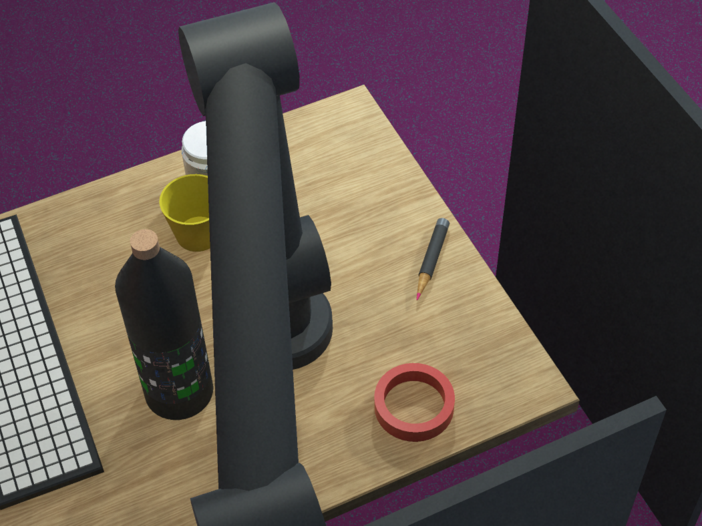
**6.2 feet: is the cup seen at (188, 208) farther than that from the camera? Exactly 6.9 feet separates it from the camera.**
yep

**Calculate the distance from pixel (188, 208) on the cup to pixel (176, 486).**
1.6 feet

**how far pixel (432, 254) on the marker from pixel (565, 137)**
1.7 feet

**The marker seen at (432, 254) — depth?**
6.7 feet

